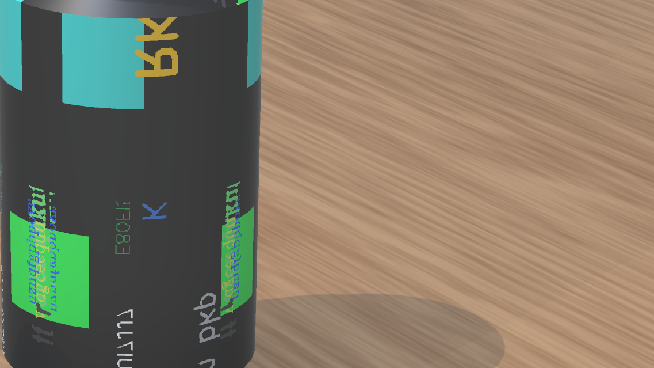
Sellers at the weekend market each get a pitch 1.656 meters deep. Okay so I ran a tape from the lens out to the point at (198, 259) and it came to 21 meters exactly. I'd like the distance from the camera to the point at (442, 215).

About 0.733 meters

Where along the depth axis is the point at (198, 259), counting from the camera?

I think there's been a mix-up: it looks like 0.588 meters, not 21 meters.

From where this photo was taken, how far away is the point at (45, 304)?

About 0.592 meters

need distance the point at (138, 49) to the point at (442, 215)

About 0.189 meters

